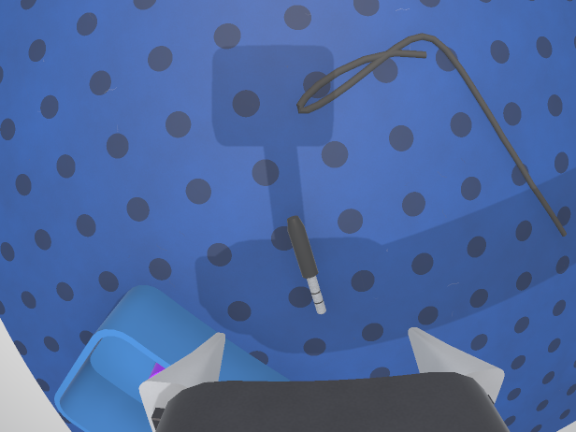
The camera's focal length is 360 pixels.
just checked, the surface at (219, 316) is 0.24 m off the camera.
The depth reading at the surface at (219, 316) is 0.24 m.
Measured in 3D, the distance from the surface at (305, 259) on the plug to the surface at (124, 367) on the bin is 0.169 m.
